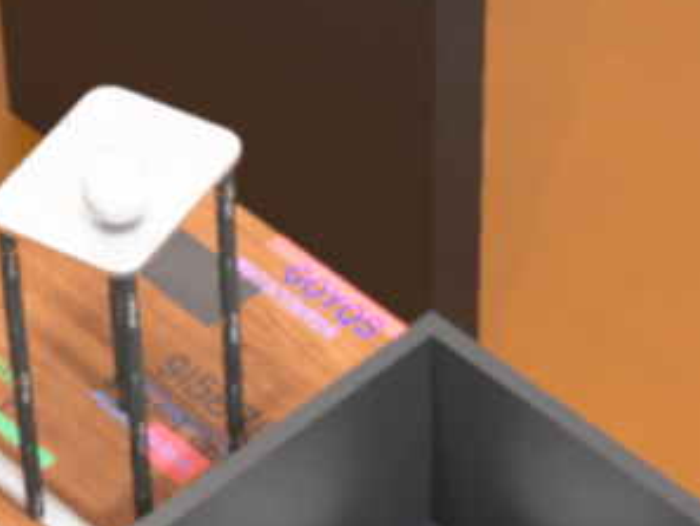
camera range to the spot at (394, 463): 219cm.
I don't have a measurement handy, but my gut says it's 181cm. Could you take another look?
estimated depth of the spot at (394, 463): 219cm.
